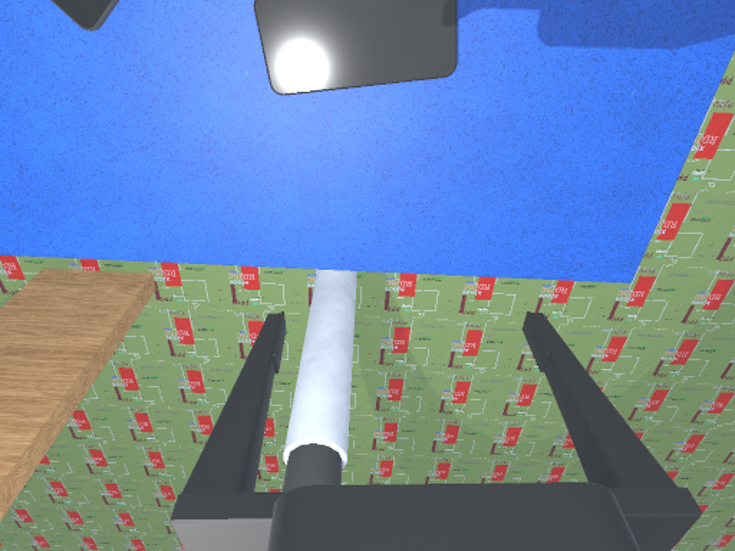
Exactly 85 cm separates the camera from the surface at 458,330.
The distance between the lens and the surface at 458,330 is 85 cm.
